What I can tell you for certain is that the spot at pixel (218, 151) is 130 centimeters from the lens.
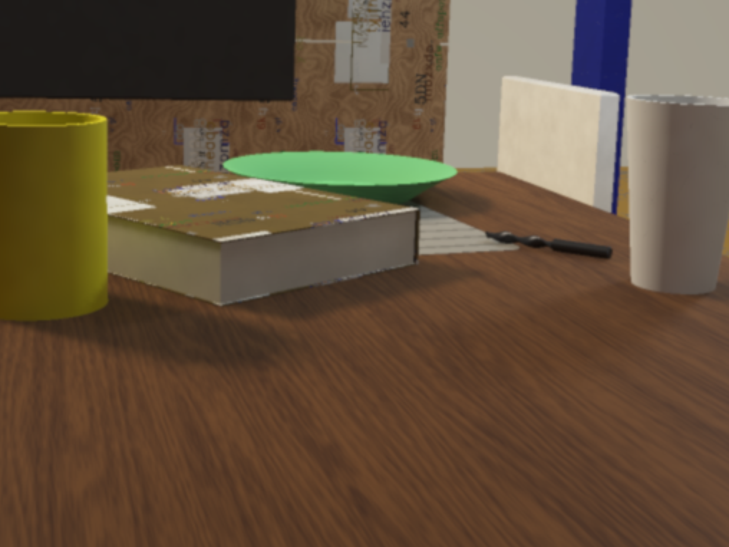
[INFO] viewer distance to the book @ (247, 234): 64.5 centimeters
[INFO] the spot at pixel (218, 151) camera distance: 130 centimeters
